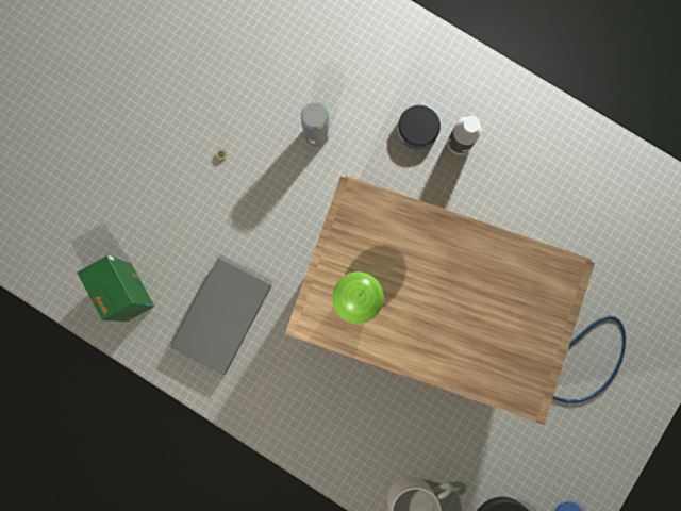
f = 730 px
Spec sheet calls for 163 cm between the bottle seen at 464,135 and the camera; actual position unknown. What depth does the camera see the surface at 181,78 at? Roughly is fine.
151 cm.
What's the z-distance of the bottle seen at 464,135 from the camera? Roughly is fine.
138 cm.
